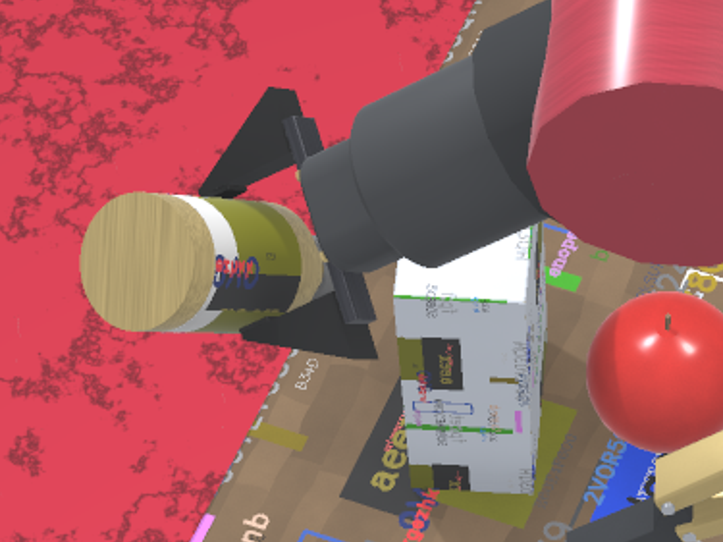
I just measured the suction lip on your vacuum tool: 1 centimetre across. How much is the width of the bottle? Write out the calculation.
Distance from the camera ≈ 132.7 cm
Endpoints: (206, 333), (210, 198)
Apparent span = √((210 − 206)² + (333 − 198)²) = 135 px
Focal length ≈ 3340 px
Real span = distance from the camera × apparent span / focal length = 132.7 × 135 / 3340 = 5.4 cm
